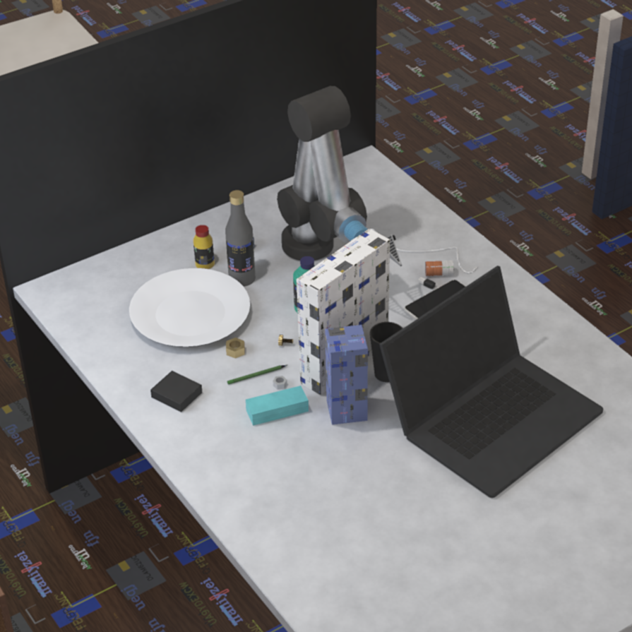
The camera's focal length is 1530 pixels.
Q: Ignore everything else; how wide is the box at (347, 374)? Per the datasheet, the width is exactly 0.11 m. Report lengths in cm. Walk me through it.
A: Real size ≈ 11.0 cm (as stated)
Answer: 11.0 cm
